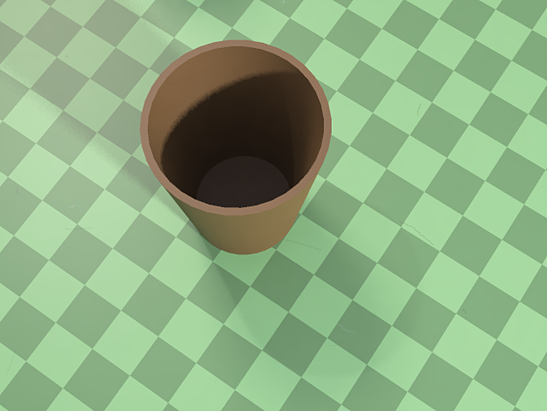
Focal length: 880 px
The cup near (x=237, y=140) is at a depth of 42.1 cm.
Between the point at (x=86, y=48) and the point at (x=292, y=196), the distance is 18.1 cm.
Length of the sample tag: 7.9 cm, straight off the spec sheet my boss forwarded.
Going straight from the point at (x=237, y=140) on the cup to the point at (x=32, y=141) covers 10.5 cm.
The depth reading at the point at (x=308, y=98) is 35.8 cm.
